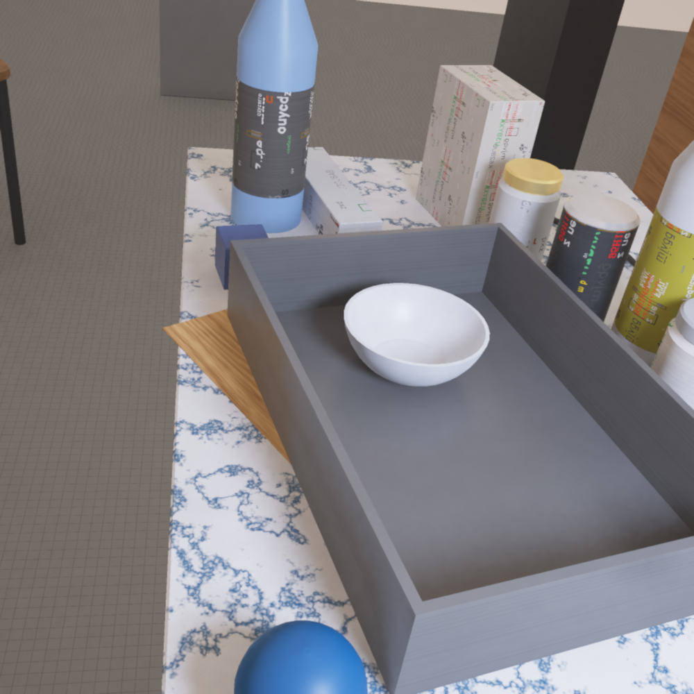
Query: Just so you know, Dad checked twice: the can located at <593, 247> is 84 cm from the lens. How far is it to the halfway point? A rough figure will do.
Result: Going by the figure you gave, it's 42 cm.
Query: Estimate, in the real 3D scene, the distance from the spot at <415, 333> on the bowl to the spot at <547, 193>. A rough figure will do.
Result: It comes to 23 cm.
